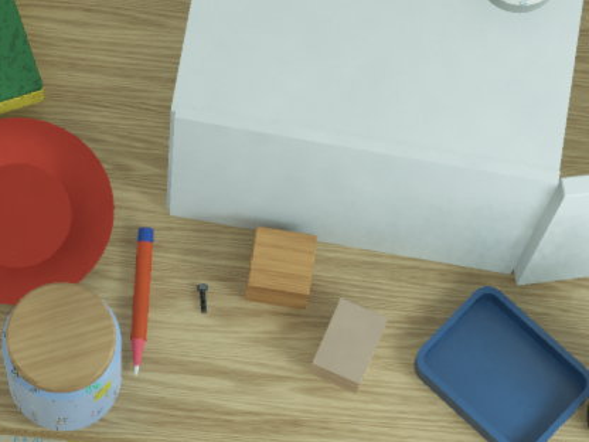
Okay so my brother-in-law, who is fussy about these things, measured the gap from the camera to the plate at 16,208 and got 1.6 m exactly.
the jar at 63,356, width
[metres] roughly 0.07 m
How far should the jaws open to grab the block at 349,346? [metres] roughly 0.03 m
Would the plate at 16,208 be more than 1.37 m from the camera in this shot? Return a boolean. true
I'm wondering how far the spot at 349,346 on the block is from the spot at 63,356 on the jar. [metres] roughly 0.19 m
